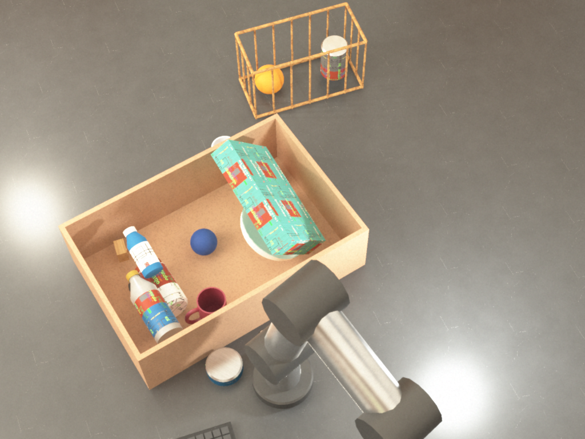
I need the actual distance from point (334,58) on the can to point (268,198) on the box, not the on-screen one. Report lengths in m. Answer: 0.58
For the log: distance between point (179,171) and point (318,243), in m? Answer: 0.38
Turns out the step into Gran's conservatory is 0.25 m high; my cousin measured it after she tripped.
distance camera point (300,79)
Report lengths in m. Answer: 2.61
